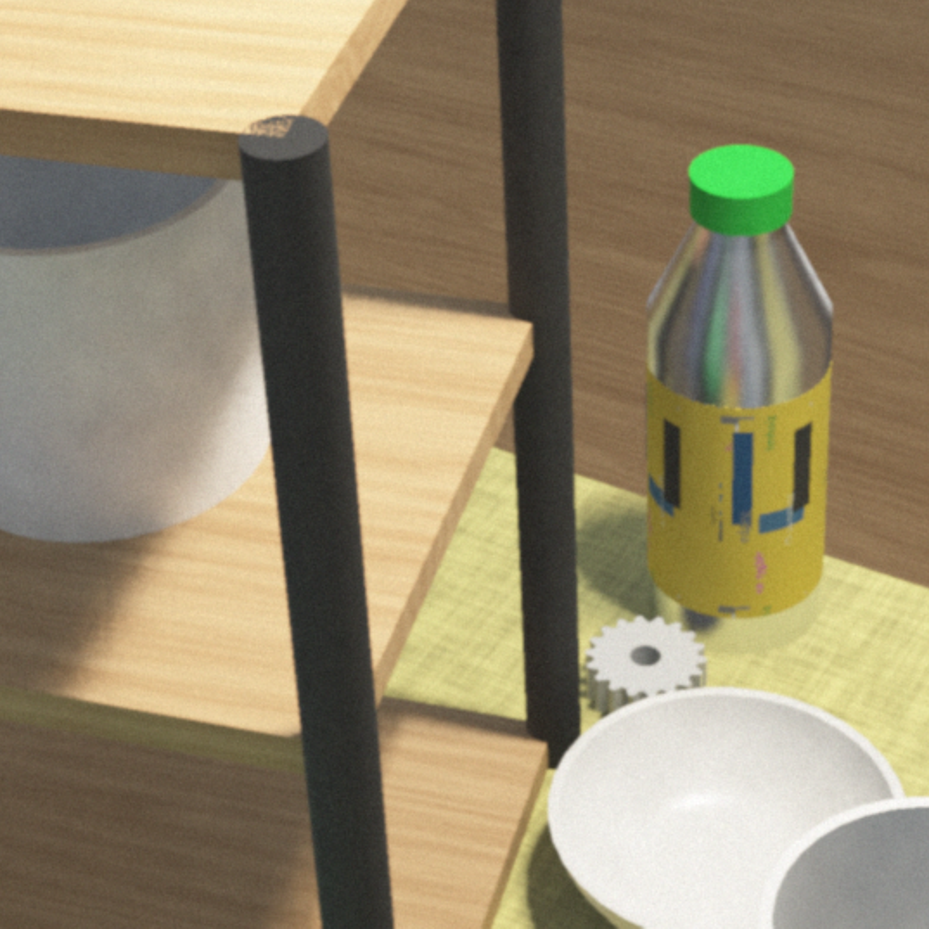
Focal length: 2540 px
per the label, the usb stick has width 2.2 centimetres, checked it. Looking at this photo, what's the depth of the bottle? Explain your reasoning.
Physical span ~ 5.5 cm
Edge pixels: (646, 400), (829, 400)
Span in pixels = 829 - 646 = 183 px
Distance from the camera = focal length * physical span / span in pixels = 2540 * 5.5 / 183 = 76.3 cm
